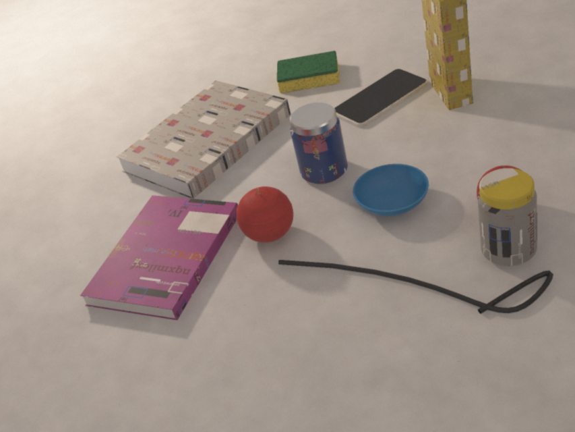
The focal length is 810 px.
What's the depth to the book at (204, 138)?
Approximately 130.9cm
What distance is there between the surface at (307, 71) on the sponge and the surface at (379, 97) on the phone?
Approximately 14.8cm
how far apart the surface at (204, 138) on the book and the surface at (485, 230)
Approximately 51.7cm
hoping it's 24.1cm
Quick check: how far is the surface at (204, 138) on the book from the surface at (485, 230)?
Approximately 51.7cm
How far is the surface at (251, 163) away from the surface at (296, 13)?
Approximately 50.2cm
